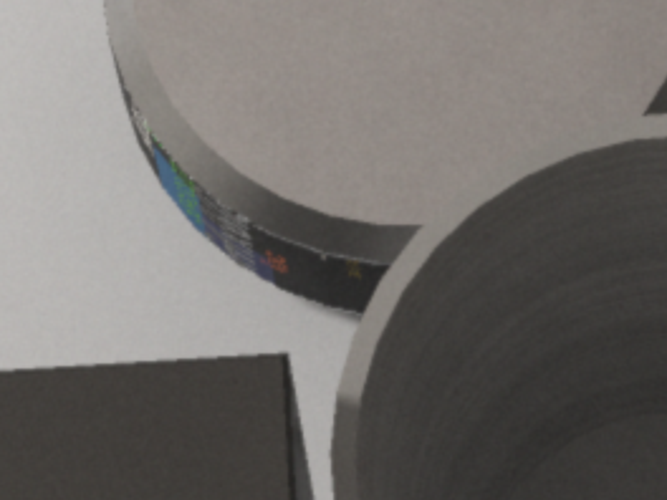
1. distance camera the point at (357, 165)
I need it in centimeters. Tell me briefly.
The camera sees the point at (357, 165) at a depth of 72.5 centimeters.
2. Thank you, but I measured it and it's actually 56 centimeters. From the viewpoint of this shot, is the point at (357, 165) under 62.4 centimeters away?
yes
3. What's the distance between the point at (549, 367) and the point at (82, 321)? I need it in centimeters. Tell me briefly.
Taking depth into account, the point at (549, 367) and the point at (82, 321) are 5.7 centimeters apart.
